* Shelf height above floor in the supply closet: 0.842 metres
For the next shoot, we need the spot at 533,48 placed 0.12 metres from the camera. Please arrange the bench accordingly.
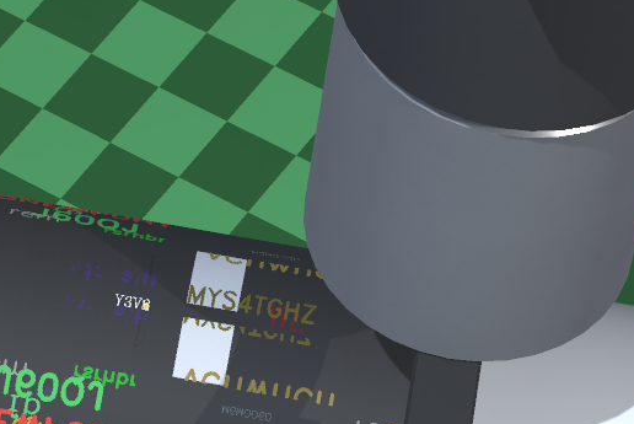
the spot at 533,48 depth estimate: 0.78 metres
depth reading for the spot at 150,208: 2.504 metres
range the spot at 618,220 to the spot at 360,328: 0.08 metres
